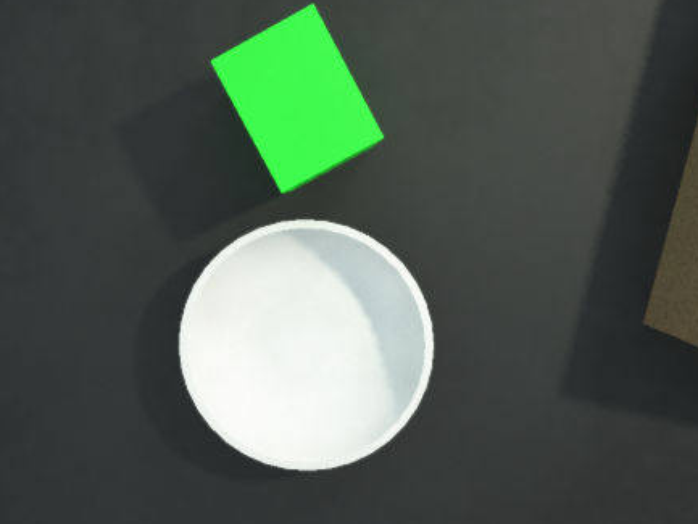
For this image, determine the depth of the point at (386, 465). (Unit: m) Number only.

0.272

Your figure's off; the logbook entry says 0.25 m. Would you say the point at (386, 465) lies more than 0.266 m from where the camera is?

nope

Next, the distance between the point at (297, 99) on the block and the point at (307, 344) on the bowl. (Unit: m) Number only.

0.095

